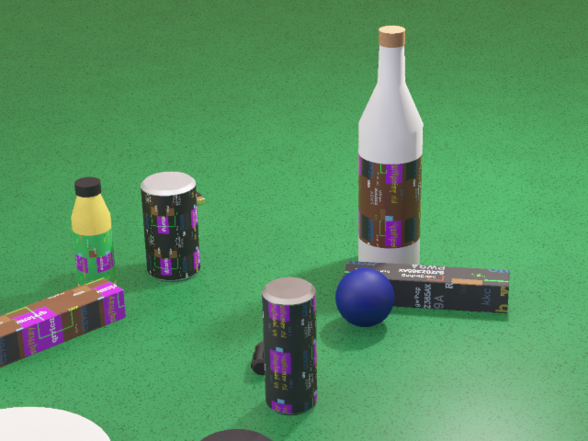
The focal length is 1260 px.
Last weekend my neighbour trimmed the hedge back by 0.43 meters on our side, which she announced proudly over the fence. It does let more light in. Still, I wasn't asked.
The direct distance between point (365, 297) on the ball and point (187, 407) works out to 0.24 meters.
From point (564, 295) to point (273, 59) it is 0.99 meters.
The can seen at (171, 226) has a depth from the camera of 1.5 meters.
